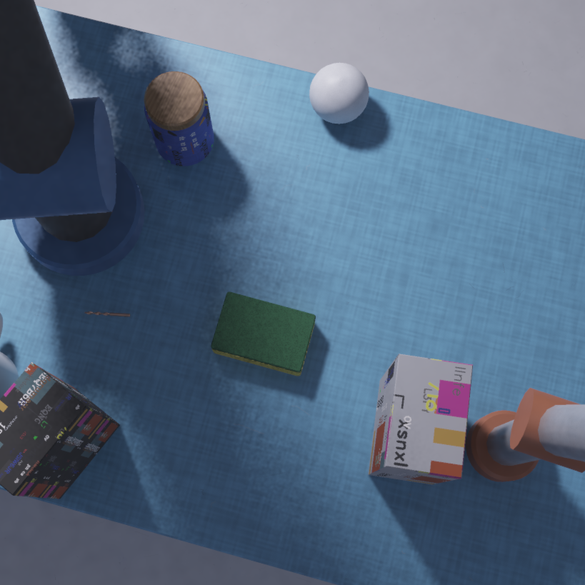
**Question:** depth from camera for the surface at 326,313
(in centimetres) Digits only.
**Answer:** 96

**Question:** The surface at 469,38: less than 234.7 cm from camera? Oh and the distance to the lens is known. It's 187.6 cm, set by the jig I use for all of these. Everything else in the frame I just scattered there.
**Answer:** yes

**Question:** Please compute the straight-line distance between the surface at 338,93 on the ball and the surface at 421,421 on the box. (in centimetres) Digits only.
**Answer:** 40.2

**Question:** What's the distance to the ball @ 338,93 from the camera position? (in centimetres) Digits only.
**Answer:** 100.6

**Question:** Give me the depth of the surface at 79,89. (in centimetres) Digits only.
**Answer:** 107.7

